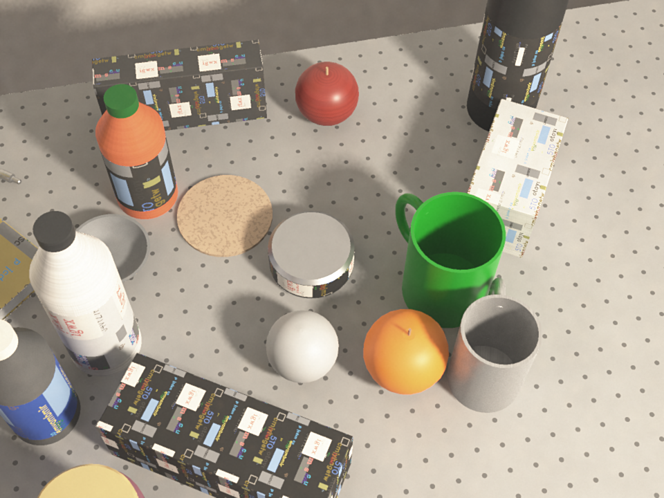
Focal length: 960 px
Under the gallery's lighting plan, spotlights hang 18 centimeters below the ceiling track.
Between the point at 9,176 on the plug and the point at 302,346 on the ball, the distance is 38.5 centimeters.
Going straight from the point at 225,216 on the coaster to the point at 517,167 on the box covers 30 centimeters.
